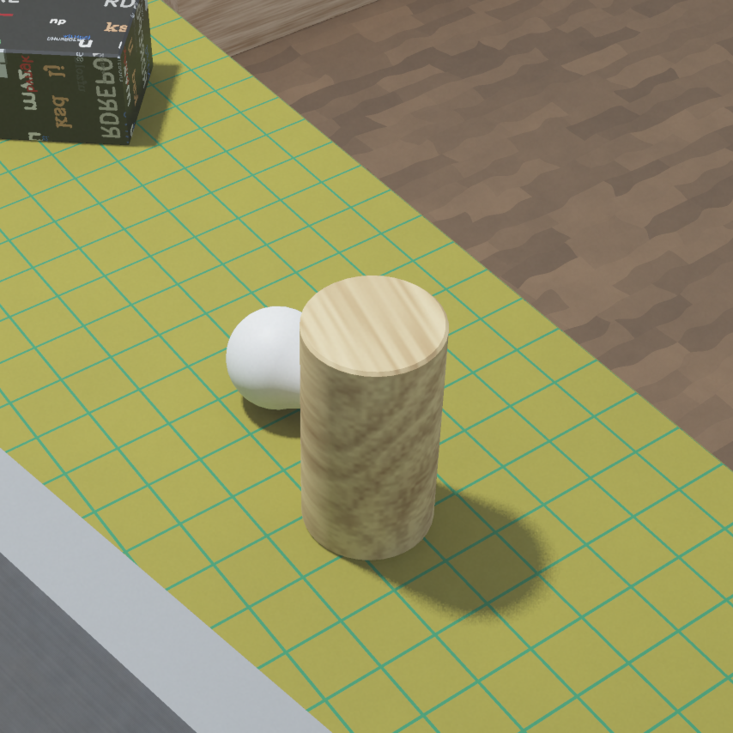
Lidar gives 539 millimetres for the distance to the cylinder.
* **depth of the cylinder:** 539 millimetres
